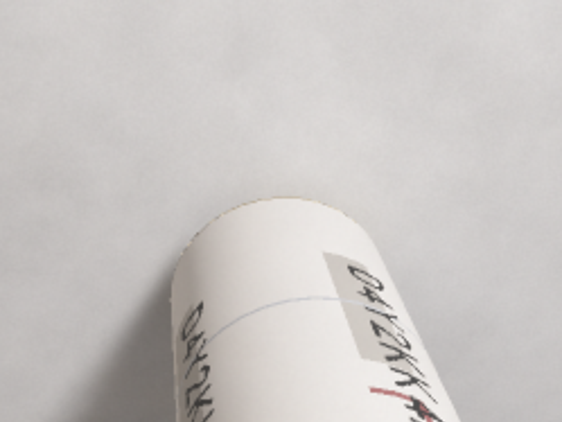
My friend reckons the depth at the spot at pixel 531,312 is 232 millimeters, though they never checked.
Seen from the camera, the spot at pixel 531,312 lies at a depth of 297 millimeters.
